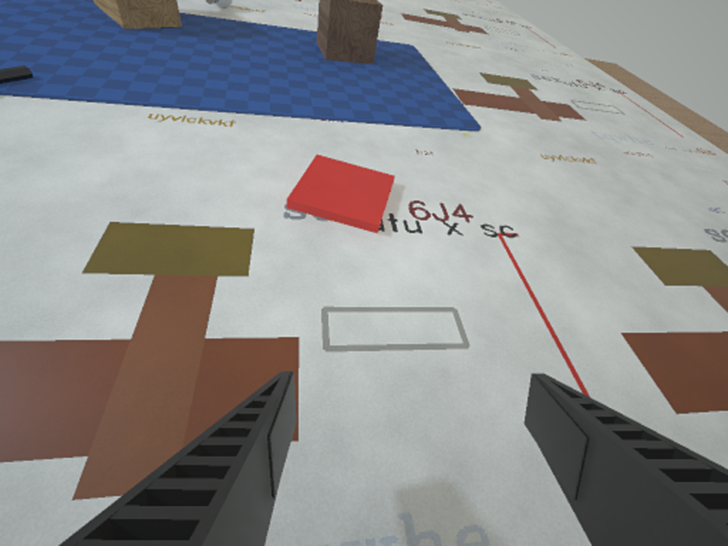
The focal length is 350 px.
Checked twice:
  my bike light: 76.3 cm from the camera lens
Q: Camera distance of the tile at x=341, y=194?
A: 20.1 cm
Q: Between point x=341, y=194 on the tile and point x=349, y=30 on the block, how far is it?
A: 23.8 cm
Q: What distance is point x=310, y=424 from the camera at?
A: 12 cm
